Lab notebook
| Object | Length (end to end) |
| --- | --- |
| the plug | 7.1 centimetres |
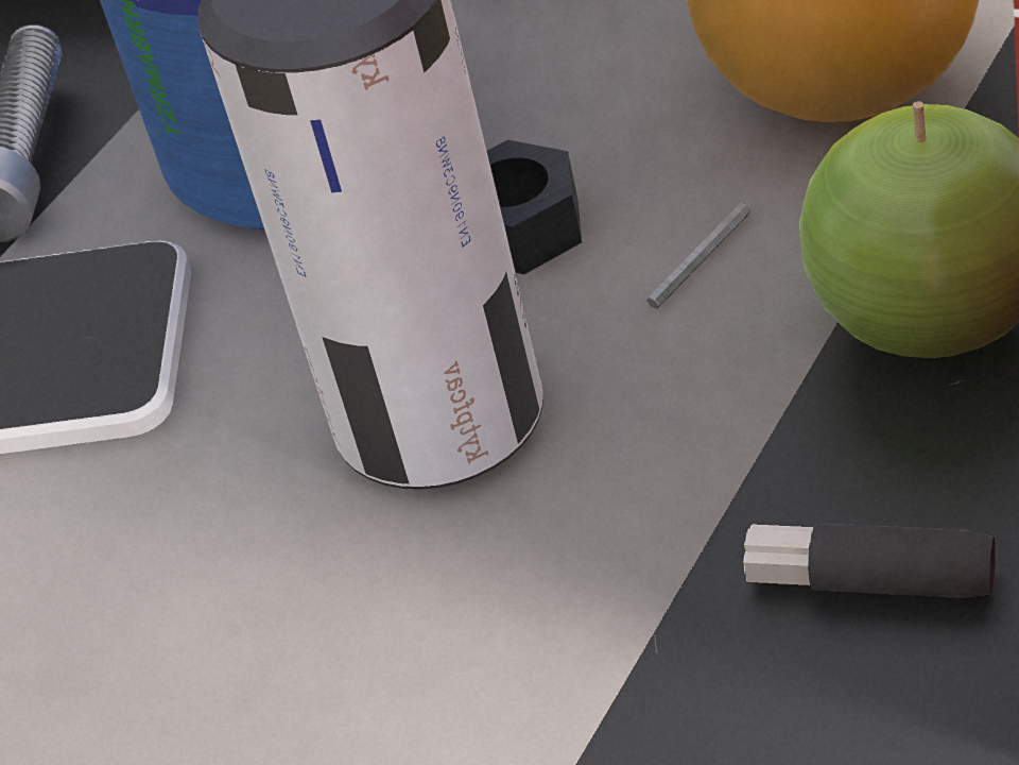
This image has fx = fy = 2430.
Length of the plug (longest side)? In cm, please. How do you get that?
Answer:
Actual span ≈ 7.1 cm (as stated)
There's nothing to calculate: the length is 7.1 cm.
